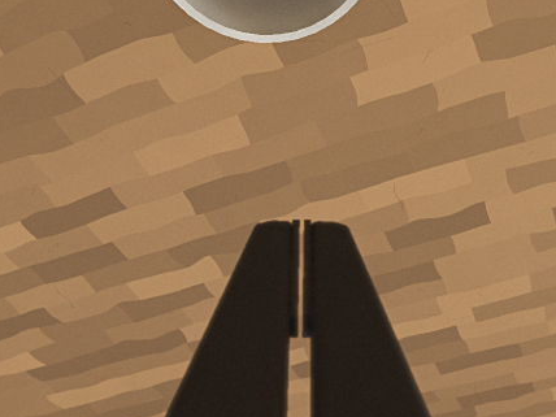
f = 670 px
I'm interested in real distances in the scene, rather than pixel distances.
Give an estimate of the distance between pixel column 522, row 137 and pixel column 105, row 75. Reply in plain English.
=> Straight-line distance, pixel column 522, row 137 to pixel column 105, row 75: 0.239 m.
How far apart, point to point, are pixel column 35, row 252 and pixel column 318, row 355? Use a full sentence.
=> A straight line from pixel column 35, row 252 to pixel column 318, row 355 would be 0.399 m long.
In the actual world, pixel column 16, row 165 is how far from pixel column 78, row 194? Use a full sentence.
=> Taking depth into account, pixel column 16, row 165 and pixel column 78, row 194 are 0.039 m apart.
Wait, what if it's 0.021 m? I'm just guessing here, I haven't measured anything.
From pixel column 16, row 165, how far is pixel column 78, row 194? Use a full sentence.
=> Going straight from pixel column 16, row 165 to pixel column 78, row 194 covers 0.039 m.
